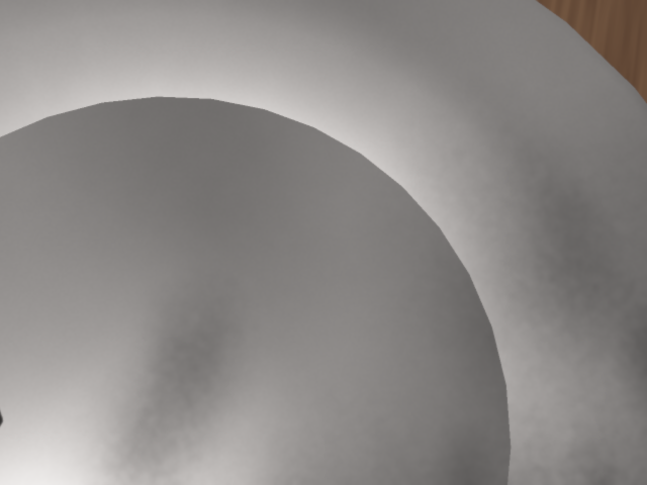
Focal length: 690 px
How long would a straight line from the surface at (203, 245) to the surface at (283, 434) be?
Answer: roughly 0.047 m
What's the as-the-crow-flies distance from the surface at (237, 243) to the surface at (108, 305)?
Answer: roughly 0.032 m
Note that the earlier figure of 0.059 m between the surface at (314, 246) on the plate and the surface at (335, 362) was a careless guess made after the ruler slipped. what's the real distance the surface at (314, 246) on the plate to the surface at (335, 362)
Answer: roughly 0.028 m
